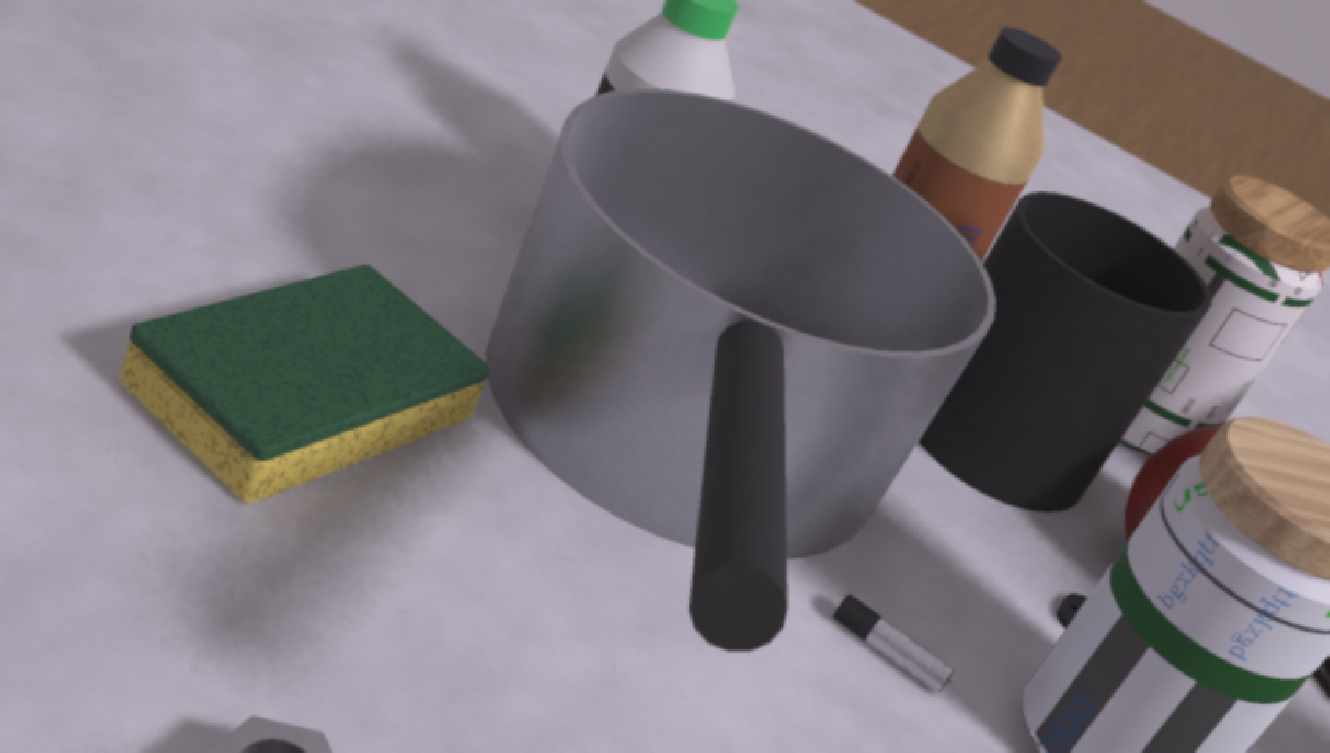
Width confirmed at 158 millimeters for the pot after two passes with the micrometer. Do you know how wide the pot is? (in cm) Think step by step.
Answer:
True size ≈ 15.8 cm (as stated)
So the width is 15.8 cm.
